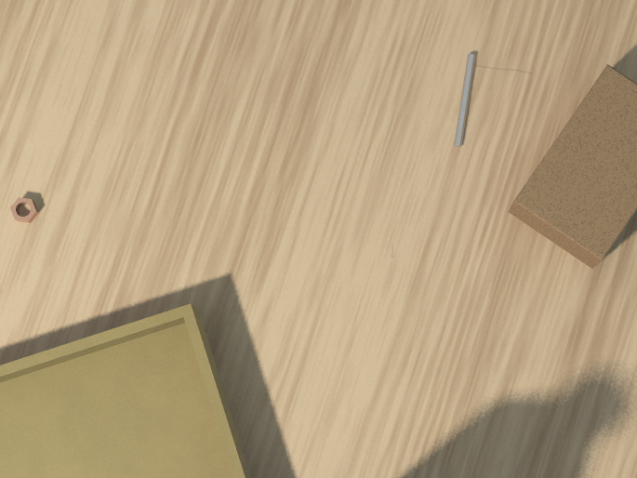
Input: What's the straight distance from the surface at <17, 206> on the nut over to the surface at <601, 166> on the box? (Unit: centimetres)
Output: Approximately 32.4cm
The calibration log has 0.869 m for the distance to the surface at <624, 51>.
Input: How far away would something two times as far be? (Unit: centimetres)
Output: 173.8cm
